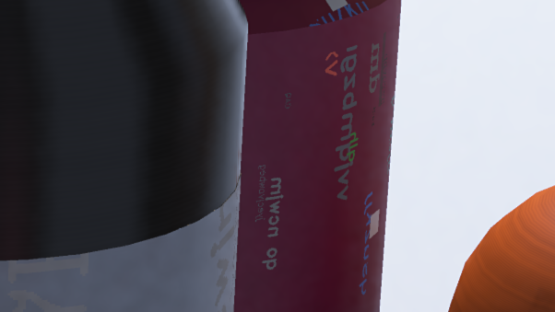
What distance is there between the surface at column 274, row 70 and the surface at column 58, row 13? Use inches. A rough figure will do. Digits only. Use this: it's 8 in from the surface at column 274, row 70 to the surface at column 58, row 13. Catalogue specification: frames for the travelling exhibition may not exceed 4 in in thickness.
8
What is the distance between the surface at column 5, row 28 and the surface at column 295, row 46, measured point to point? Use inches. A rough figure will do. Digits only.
8
